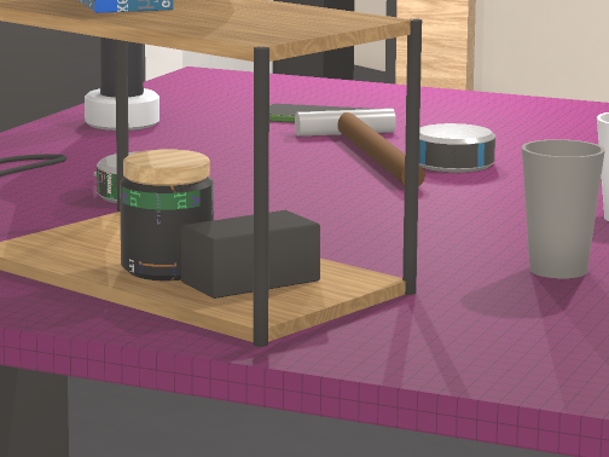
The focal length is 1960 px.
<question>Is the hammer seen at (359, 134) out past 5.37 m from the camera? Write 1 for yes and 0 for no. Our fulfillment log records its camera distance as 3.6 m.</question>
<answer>0</answer>
